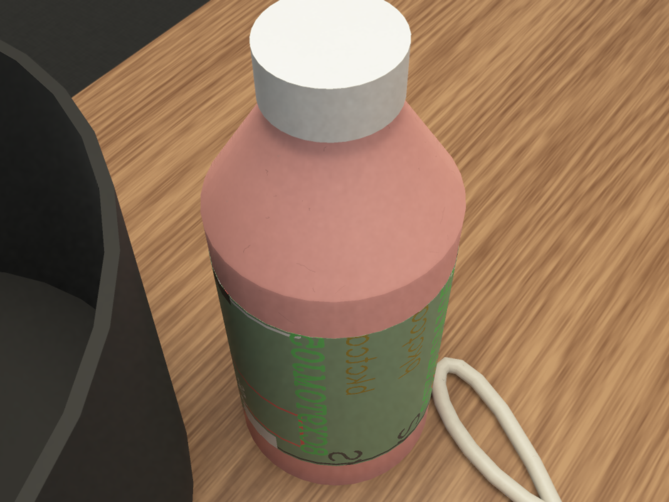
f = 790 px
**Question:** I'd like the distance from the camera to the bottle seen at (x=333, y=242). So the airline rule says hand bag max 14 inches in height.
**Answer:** 6.2 inches

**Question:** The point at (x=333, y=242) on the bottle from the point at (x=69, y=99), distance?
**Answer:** 2.8 inches

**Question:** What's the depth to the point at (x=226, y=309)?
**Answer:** 7.5 inches

